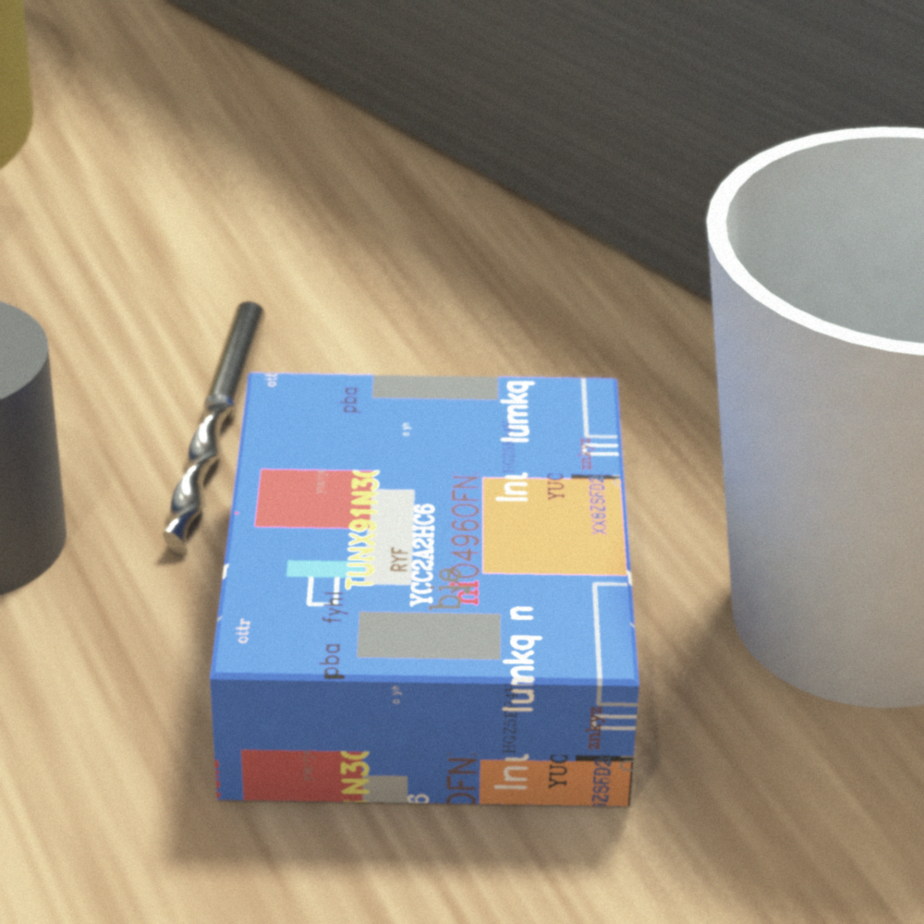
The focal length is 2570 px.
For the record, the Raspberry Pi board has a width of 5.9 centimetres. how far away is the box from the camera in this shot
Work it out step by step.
Physical size ≈ 6.9 cm
Edge pixels: (221, 586), (631, 592)
Size in the image = √((631 - 221)² + (592 - 586)²) = 410 px
Depth = focal length × physical size / size in the image = 2570 × 6.9 / 410 = 43.3 cm
